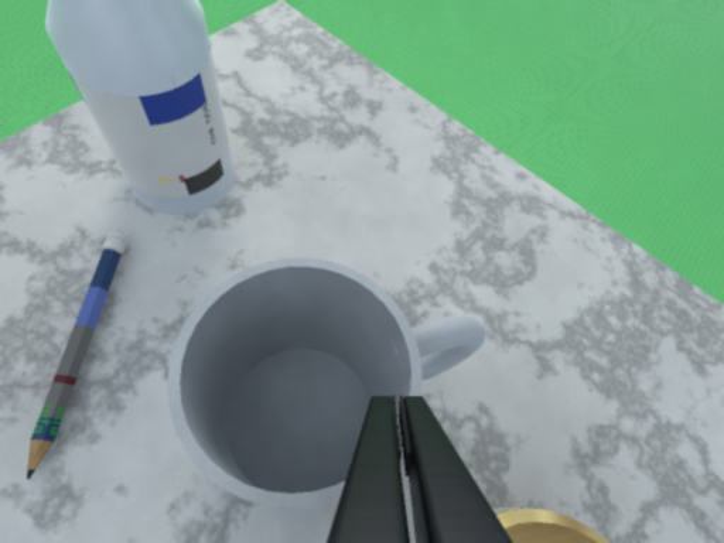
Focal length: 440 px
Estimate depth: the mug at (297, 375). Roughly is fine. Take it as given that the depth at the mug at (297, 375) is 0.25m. That's 0.25m.
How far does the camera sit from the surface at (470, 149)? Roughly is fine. 0.36m.
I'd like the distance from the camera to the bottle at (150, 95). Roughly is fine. The depth is 0.21m.
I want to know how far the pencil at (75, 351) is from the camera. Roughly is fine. The camera is 0.24m from the pencil at (75, 351).
